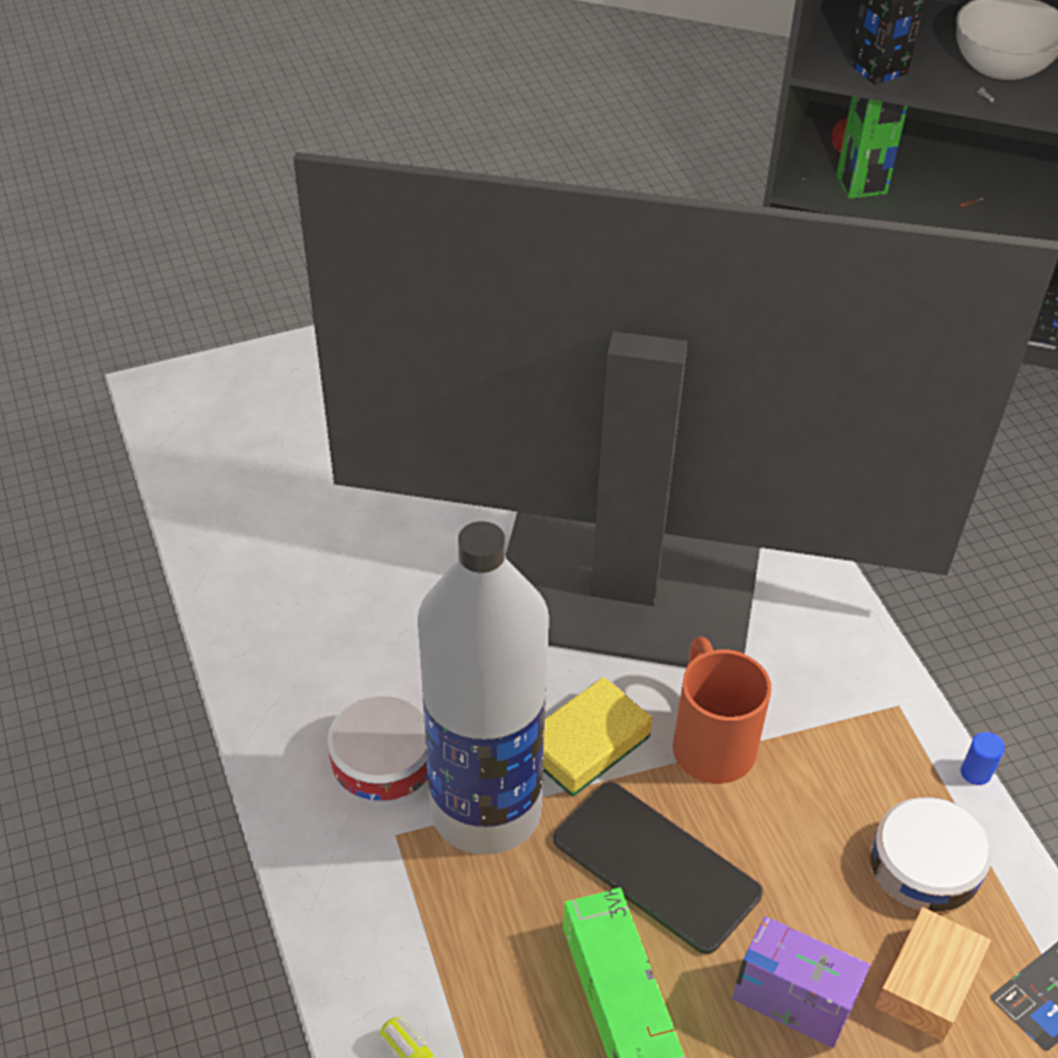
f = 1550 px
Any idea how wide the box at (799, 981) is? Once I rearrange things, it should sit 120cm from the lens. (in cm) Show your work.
Depth ≈ 106.0 cm
Edge pixels: (744, 956), (850, 1005)
Size in the image = √((850 − 744)² + (1005 − 956)²) = 117 px
True size = depth × size in the image / focal length = 106.0 × 117 / 1550 = 8.0 cm
